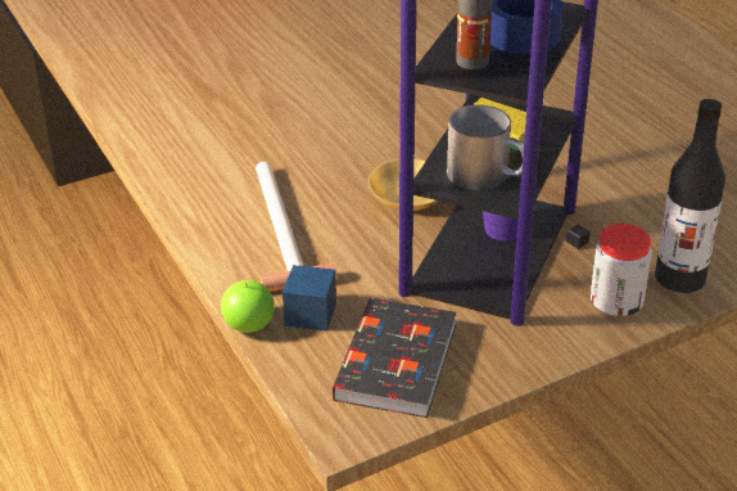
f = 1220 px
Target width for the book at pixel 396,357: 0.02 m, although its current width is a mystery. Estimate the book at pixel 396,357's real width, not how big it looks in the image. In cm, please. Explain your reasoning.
Depth ≈ 165.0 cm
Endpoints: (350, 342), (441, 371)
Apparent size = √((441 - 350)² + (371 - 342)²) = 96 px
Actual size = depth × apparent size / focal length = 165.0 × 96 / 1220 = 13.0 cm
